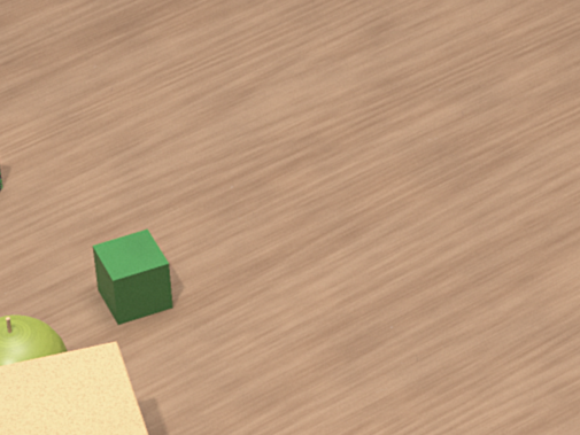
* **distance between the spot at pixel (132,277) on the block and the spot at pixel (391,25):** 0.35 meters
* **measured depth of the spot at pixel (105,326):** 1.39 meters
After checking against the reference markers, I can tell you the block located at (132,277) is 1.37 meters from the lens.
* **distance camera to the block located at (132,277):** 1.37 meters
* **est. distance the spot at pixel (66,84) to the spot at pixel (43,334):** 0.32 meters
